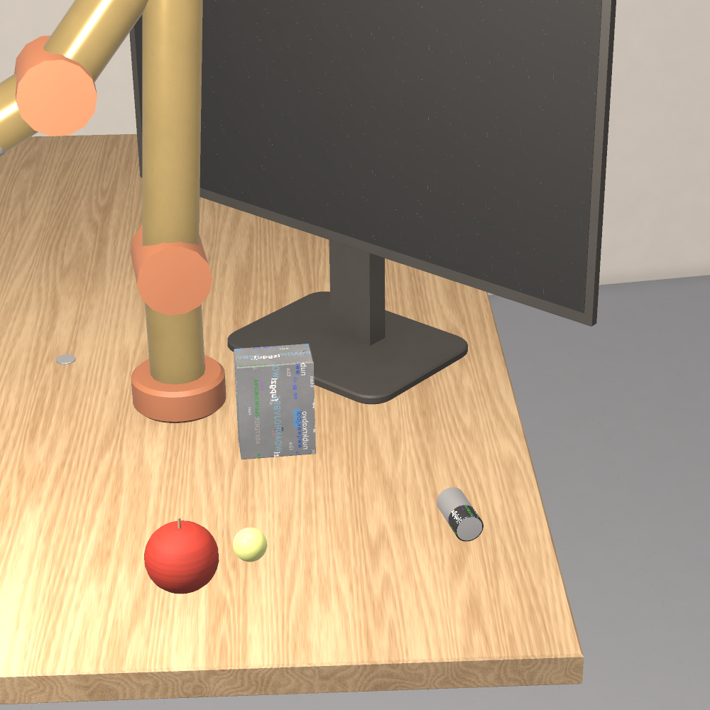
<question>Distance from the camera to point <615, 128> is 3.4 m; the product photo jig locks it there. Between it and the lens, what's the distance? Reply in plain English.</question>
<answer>Based on your figure, 3.4 m.</answer>
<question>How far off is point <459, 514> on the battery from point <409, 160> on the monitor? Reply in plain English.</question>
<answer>I get 0.32 m.</answer>
